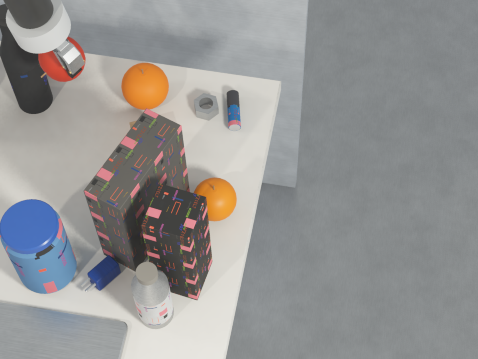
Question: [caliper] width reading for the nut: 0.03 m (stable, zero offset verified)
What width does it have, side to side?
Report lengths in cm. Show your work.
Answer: True span = 3.0 cm (your figure)
Answer: 3.0 cm
